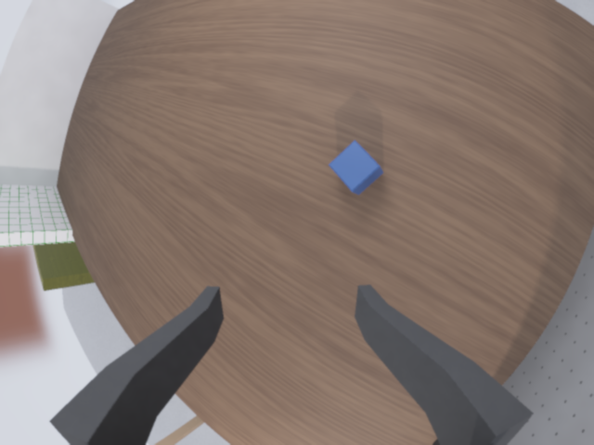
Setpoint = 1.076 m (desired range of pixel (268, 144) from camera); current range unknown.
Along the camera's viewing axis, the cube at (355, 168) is 0.248 m out.
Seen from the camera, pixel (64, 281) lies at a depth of 1.049 m.
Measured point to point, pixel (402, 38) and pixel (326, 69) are 0.116 m apart.
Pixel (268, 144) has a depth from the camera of 0.337 m.
